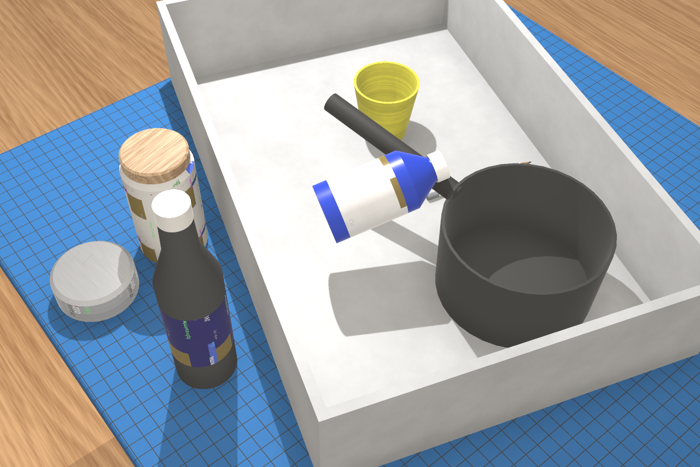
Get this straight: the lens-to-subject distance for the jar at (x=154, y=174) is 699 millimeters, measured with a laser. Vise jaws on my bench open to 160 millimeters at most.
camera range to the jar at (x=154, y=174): 699 millimeters
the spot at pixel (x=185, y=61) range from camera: 825 millimeters
